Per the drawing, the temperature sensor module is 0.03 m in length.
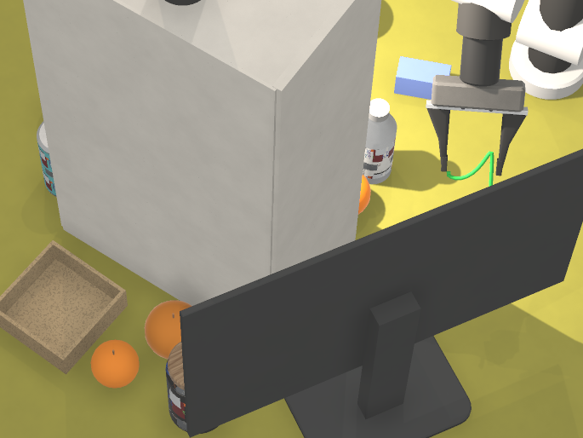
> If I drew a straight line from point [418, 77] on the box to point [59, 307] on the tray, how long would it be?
Roughly 0.61 m.
